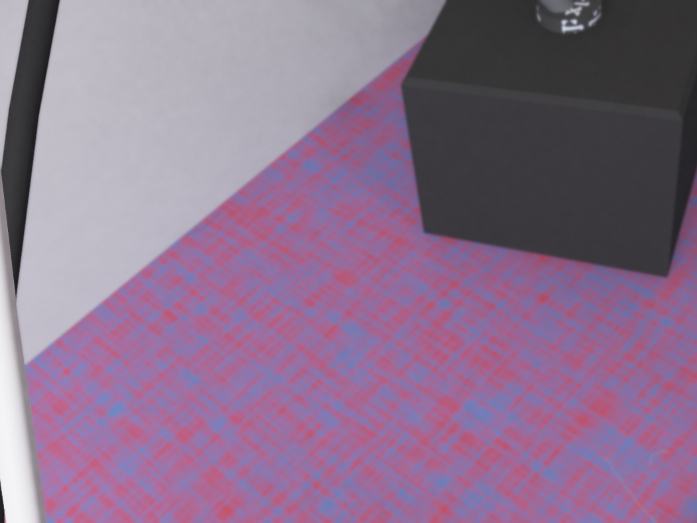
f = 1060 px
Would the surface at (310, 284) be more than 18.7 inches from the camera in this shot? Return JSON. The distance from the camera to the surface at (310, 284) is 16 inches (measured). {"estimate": false}
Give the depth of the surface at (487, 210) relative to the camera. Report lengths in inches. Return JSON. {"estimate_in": 15.3}
